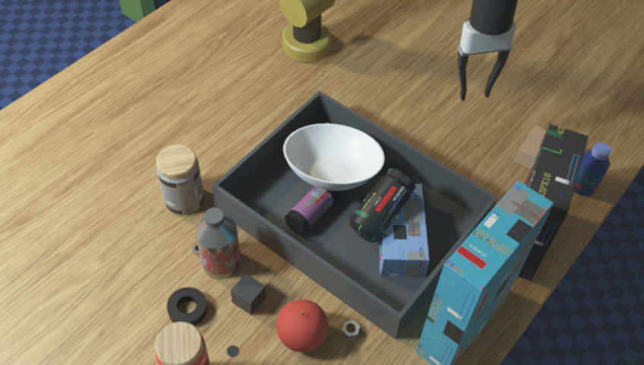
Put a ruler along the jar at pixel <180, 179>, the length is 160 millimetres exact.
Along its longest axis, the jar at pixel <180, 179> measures 160 millimetres.
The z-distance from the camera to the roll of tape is 1457 millimetres.
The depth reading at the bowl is 1656 millimetres.
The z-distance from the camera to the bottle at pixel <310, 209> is 1551 millimetres.
